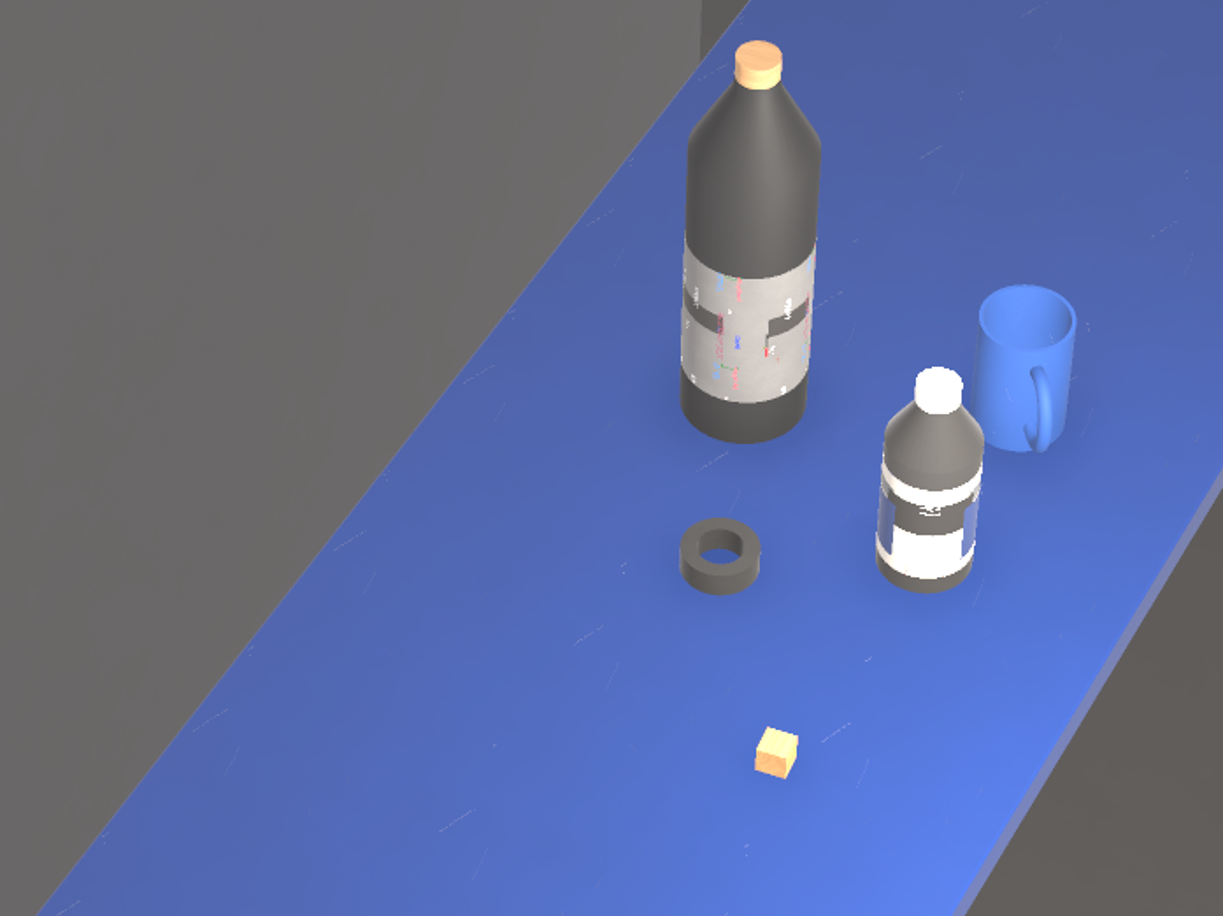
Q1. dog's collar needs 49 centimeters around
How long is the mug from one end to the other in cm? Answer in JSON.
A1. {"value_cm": 11}

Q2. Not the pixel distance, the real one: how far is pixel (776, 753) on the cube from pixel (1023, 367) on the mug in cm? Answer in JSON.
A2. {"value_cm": 35}

